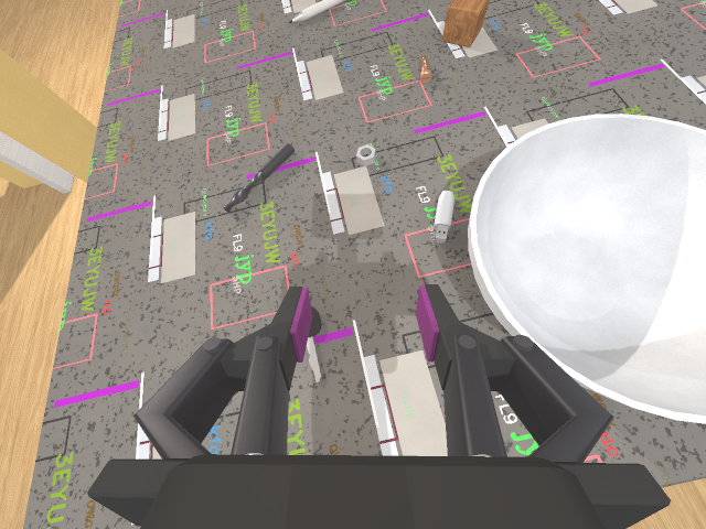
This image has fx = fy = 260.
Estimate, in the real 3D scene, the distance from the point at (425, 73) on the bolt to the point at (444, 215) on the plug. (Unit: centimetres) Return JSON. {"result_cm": 16.3}
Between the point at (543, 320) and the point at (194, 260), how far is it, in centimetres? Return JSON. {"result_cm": 27.6}
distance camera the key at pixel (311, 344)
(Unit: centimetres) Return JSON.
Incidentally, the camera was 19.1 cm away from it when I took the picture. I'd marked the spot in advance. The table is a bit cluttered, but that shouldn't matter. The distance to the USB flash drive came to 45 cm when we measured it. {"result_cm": 19.1}
